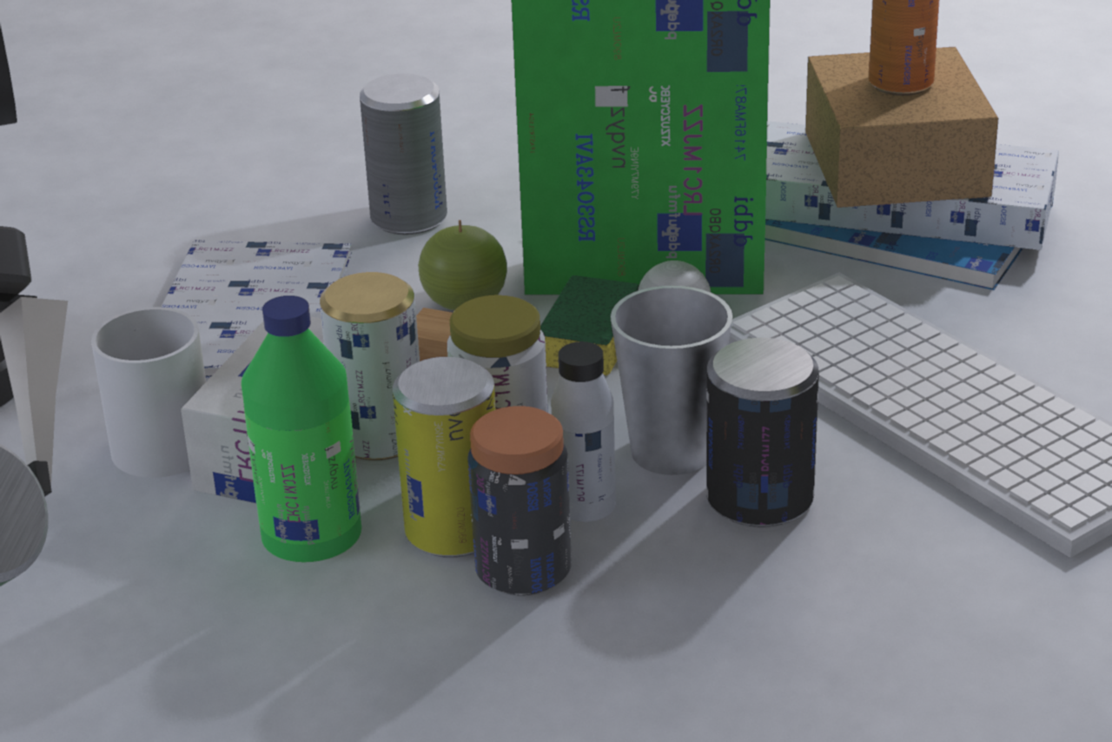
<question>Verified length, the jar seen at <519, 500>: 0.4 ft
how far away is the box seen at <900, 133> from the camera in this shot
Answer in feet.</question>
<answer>Roughly 5.5 ft</answer>
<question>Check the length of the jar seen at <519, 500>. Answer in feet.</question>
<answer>0.4 ft</answer>
